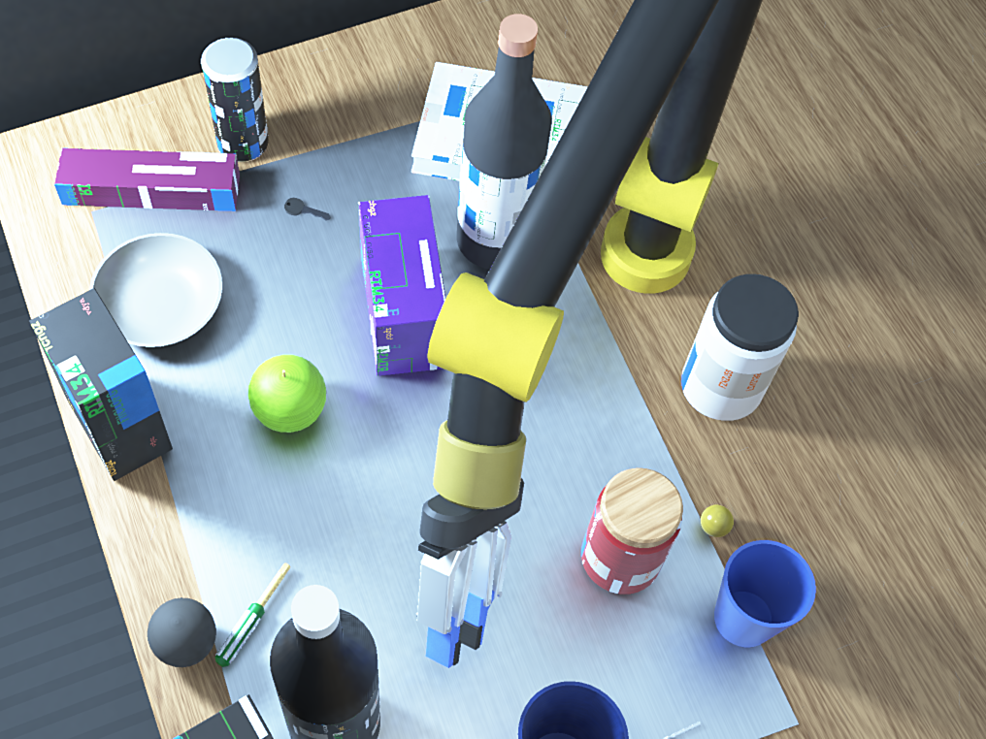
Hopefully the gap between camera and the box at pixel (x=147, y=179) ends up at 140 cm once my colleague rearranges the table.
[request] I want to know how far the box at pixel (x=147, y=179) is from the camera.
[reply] The distance between the lens and the box at pixel (x=147, y=179) is 134.2 cm.
